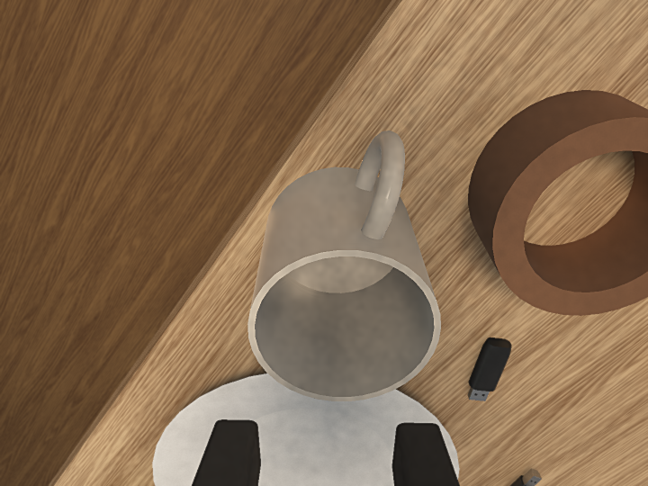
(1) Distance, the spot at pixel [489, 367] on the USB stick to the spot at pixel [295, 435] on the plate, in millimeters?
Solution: 148 mm
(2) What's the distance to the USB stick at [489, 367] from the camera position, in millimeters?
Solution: 341 mm
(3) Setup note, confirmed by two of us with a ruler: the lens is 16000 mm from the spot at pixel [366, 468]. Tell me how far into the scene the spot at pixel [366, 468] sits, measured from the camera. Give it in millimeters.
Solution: 16000 mm can't be right. It looks like about 401 mm.
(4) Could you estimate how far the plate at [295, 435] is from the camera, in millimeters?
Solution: 381 mm
